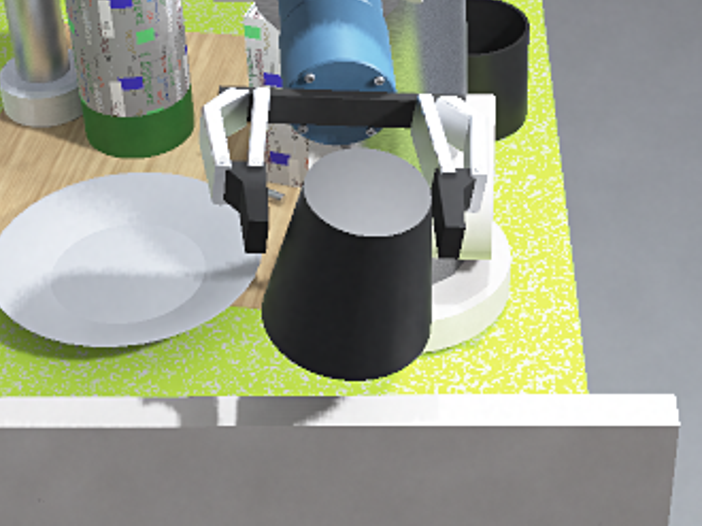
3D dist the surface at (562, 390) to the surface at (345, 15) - 0.378 m
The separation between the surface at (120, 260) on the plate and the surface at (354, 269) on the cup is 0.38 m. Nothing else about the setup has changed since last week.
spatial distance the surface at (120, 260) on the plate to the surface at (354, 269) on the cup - 0.38 m
